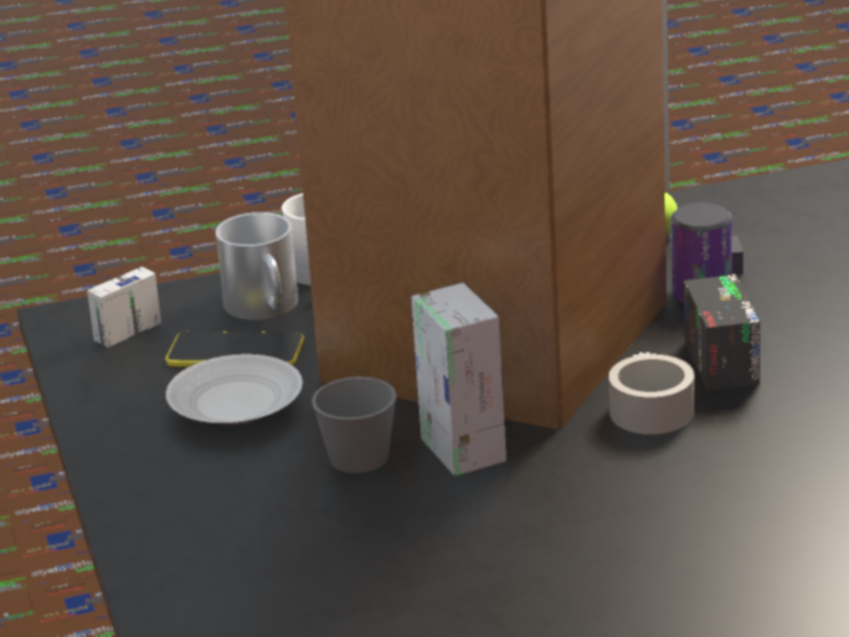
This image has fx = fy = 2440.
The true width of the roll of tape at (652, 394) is 9 centimeters.
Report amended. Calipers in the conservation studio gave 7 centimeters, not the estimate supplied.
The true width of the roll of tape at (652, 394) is 7 centimeters.
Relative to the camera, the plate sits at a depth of 213 centimeters.
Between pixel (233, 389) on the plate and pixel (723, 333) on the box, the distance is 43 centimeters.
